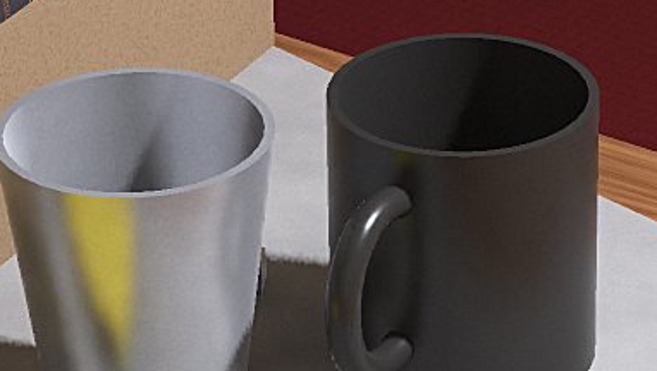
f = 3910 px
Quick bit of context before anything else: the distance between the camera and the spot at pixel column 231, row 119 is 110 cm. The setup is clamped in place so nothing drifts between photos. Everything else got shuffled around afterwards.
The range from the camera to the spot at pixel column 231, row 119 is 110 cm.
